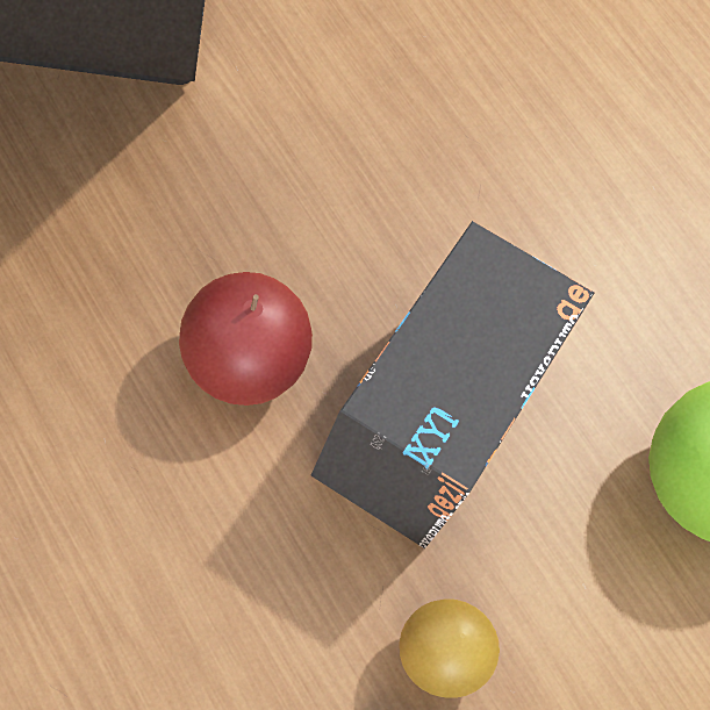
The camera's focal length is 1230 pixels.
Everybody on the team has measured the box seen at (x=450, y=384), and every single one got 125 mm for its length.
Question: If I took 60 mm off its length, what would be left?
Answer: 65 mm.

